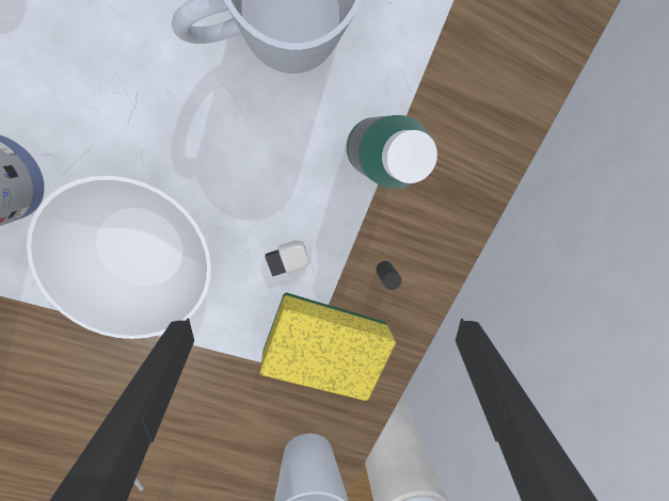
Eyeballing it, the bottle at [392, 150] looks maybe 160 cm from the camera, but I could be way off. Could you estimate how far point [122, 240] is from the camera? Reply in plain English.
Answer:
Point [122, 240] has a depth from the camera of 32.4 cm.
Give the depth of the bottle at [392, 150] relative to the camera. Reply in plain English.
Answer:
The distance from the camera to the bottle at [392, 150] is 22.2 cm.
